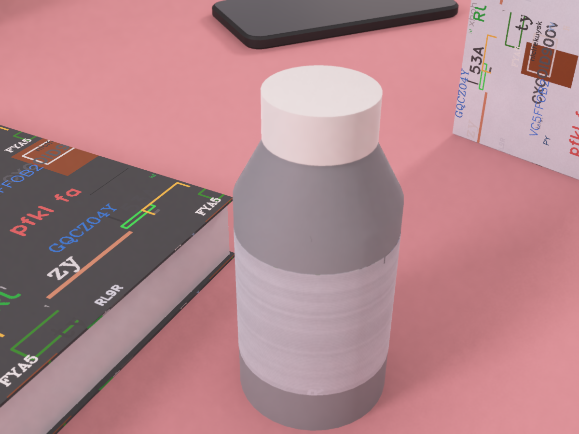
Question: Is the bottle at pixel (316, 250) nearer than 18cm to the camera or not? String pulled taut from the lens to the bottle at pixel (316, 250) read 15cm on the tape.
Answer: yes

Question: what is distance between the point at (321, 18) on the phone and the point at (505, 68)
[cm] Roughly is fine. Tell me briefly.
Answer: Straight line: 14cm.

